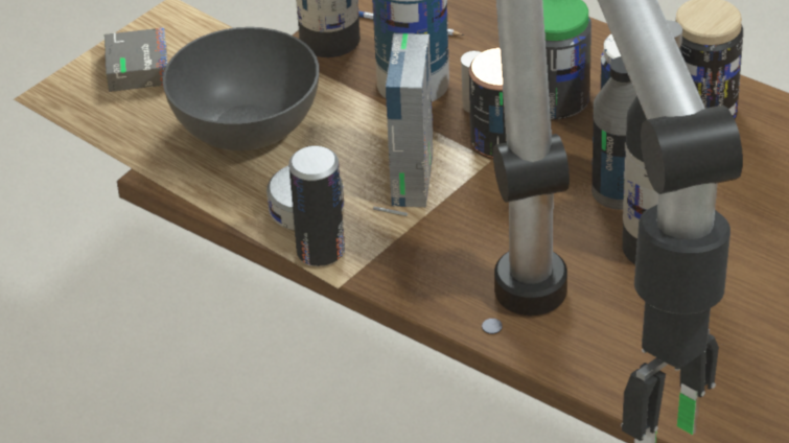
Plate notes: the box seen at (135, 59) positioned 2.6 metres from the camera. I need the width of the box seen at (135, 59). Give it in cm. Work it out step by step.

Depth = 260.0 cm, as given
Edge pixels: (106, 63), (166, 56)
Apparent size = √((166 - 106)² + (63 - 56)²) = 60 px
Focal length ≈ 2100 px
True size = depth × apparent size / focal length = 260.0 × 60 / 2100 = 7.4 cm
